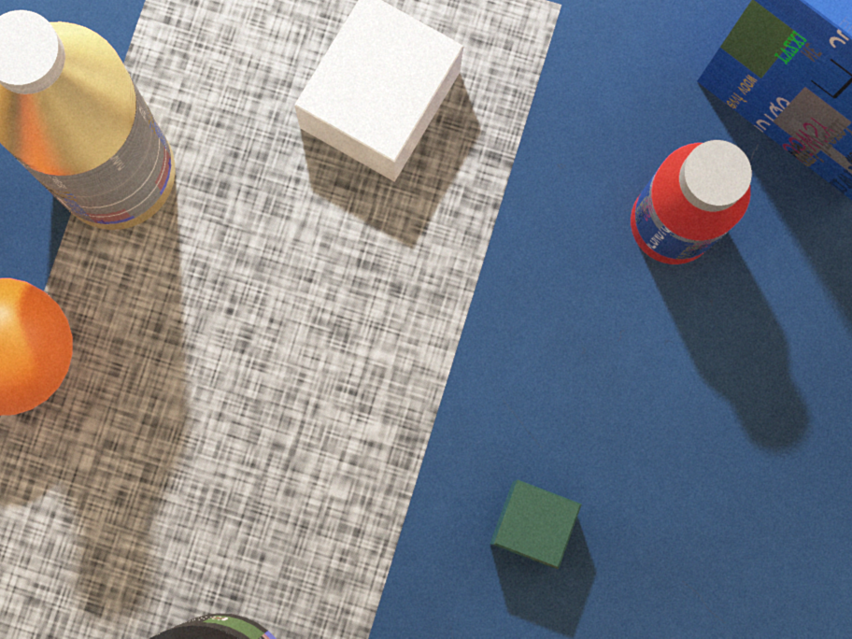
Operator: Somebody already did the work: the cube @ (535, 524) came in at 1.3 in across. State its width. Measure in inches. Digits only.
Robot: 1.3
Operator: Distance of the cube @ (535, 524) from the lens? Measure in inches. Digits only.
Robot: 27.7
